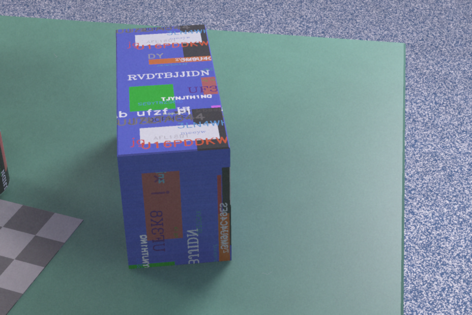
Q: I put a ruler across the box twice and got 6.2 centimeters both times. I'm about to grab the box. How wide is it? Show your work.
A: Physical size ≈ 6.2 cm, as given
No estimate is needed, so the answer is 6.2 cm.
